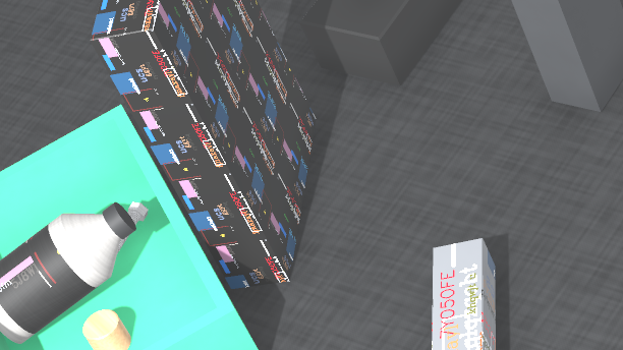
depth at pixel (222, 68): 2.06 meters
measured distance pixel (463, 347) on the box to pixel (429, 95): 0.33 meters
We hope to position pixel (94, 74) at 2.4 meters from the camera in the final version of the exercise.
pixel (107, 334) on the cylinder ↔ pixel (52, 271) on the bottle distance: 0.07 meters
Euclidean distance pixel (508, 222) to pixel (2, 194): 0.46 meters
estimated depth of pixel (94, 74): 2.42 meters
